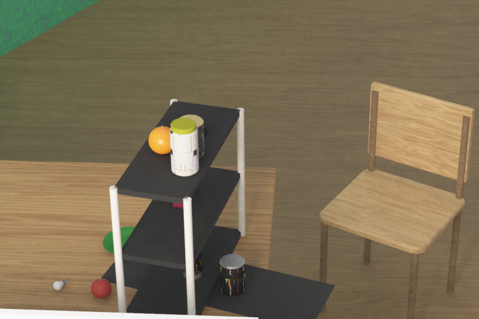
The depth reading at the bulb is 376 centimeters.
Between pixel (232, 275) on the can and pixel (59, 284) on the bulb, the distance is 52 centimeters.
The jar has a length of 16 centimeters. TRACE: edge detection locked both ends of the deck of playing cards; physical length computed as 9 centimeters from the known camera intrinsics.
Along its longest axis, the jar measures 16 centimeters.
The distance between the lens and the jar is 339 centimeters.
